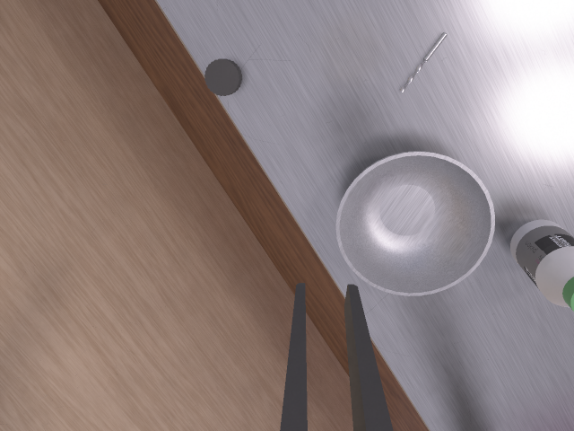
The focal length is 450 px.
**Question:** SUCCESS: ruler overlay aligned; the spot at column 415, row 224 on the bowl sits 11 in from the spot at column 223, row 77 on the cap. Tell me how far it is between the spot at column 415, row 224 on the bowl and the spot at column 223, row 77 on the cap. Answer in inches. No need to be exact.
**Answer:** 11 in

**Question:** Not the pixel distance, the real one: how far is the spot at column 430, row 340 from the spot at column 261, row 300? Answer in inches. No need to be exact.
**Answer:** About 36 in

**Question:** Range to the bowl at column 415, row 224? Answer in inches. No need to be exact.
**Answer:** About 21 in

